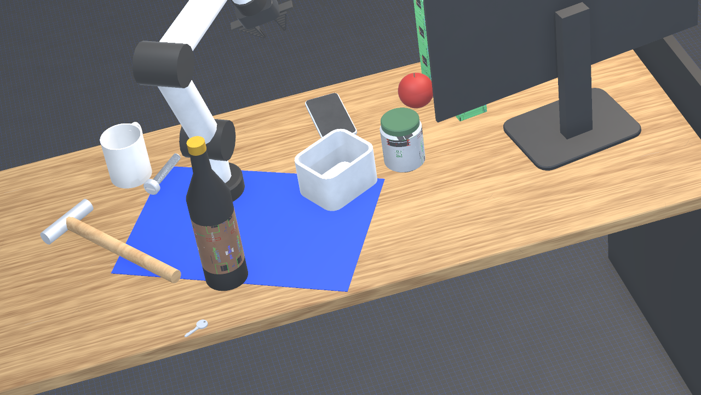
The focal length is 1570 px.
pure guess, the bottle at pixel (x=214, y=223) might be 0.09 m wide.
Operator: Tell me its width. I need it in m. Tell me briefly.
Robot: Just about 0.07m.
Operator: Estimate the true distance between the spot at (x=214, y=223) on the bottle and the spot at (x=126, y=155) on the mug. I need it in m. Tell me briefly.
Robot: It comes to 0.38m.
